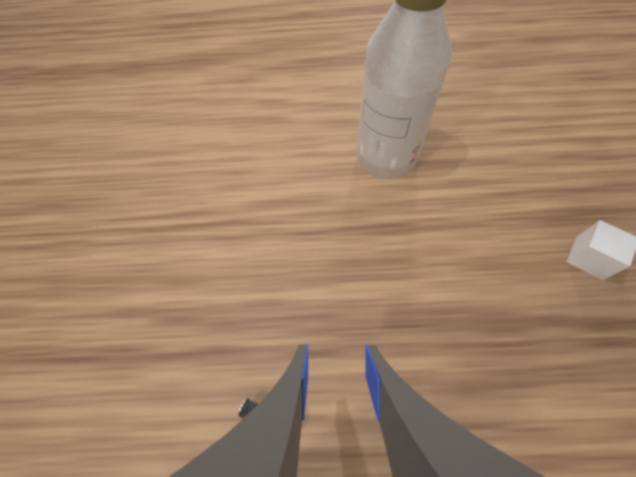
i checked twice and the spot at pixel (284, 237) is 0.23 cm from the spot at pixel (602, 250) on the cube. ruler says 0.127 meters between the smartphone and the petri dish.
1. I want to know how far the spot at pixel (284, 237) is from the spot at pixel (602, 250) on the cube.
0.23 cm can't be right. It looks like about 0.226 meters.
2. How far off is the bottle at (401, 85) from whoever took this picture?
0.214 meters, roughly.
